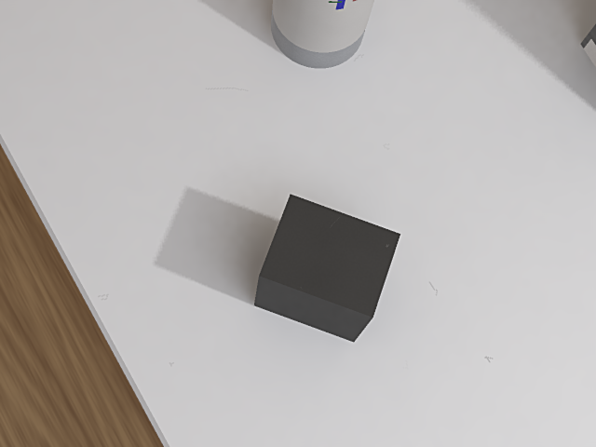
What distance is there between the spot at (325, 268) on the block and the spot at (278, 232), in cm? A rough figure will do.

2 cm

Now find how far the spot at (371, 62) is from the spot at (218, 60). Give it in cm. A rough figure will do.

7 cm

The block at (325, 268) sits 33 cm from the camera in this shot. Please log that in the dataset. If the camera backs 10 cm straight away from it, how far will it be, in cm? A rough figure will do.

43 cm

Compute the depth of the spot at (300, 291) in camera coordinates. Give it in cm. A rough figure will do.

33 cm

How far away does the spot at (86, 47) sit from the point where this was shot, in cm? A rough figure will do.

40 cm

